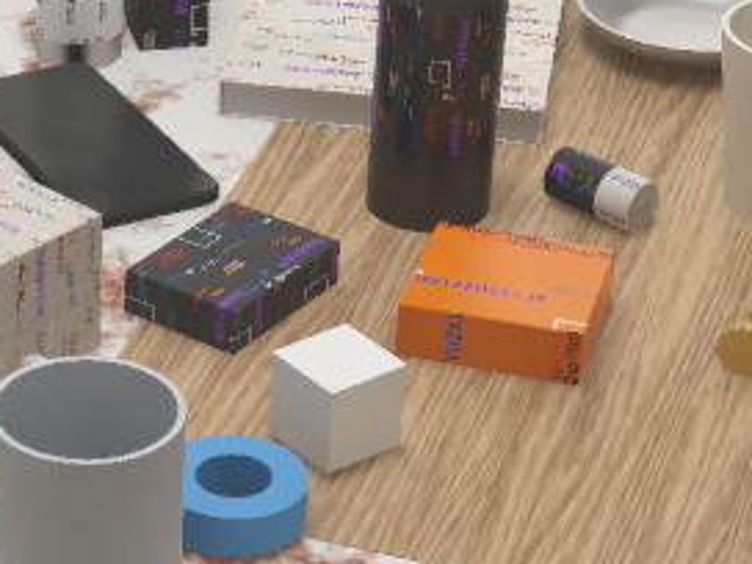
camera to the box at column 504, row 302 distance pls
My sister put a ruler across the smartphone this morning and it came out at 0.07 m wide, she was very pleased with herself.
Maybe 1.3 m.
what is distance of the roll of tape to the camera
Maybe 1.22 m.
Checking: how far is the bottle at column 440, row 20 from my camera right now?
1.35 m, roughly.
